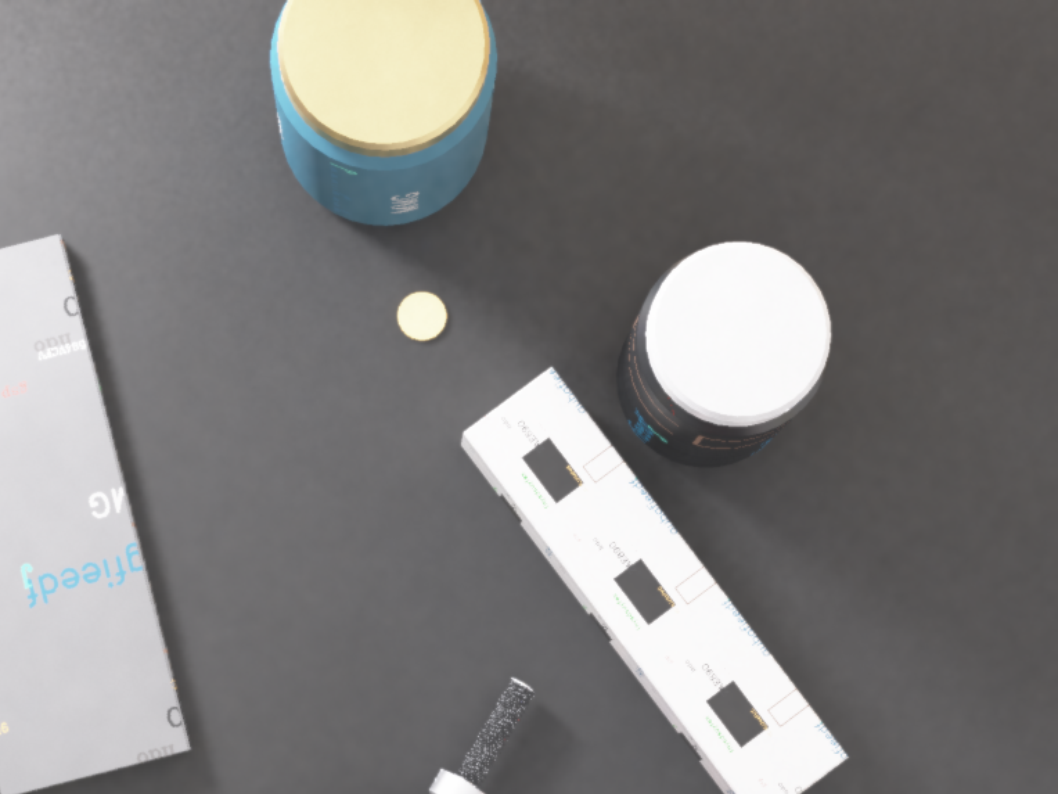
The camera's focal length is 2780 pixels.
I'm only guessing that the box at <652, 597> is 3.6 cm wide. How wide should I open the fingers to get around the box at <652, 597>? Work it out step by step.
Distance ≈ 110.3 cm
Endpoints: (603, 634), (699, 561)
Apparent span = √((699 − 603)² + (634 − 561)²) = 121 px
Physical span = distance × apparent span ÷ focal length = 110.3 × 121 ÷ 2780 = 4.8 cm
